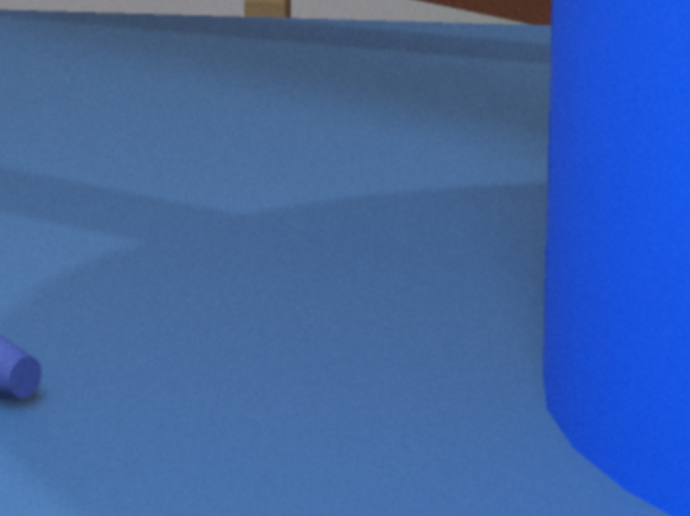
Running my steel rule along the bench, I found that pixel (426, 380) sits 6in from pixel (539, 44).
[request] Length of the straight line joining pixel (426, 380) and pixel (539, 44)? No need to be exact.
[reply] 6in.
